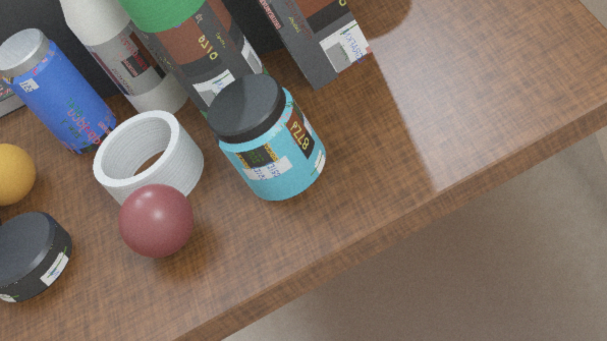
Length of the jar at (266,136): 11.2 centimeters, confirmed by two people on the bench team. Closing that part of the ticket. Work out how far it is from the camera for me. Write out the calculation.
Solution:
Real span ≈ 11.2 cm (as stated)
Edges: (230, 84), (301, 190)
Span in pixels = √((301 - 230)² + (190 - 84)²) = 128 px
Focal length ≈ 970 px
Distance = focal length · real span / span in pixels = 970 · 11.2 / 128 = 84.9 cm
